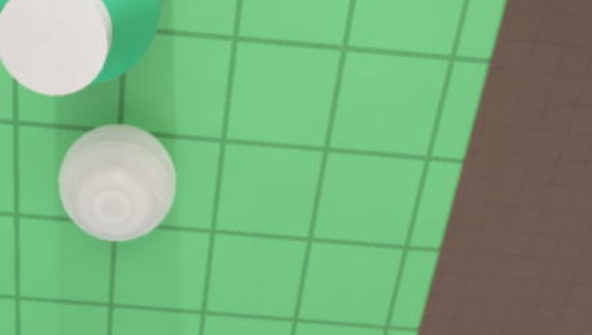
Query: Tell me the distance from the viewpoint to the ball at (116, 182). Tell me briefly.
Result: Relative to the camera, the ball at (116, 182) sits at a depth of 32 centimetres.
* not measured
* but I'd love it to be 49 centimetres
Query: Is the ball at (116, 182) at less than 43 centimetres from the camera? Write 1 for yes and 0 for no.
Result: 1
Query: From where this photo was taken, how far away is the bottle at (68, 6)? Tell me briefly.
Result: The bottle at (68, 6) is at a depth of 19 centimetres.
